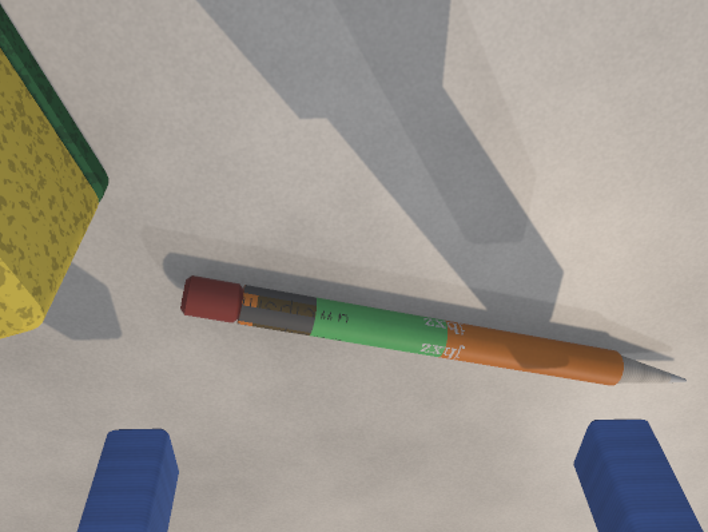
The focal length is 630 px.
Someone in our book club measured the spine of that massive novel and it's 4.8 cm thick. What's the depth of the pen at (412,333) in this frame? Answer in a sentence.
The depth of the pen at (412,333) is 13 cm.
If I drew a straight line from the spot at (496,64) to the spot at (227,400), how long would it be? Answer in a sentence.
The Euclidean distance from the spot at (496,64) to the spot at (227,400) measures 9.6 cm.
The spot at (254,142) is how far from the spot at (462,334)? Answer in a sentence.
The distance from the spot at (462,334) to the spot at (254,142) is 5.9 cm.
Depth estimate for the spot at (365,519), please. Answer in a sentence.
The camera is separated from the spot at (365,519) by 18.6 cm.
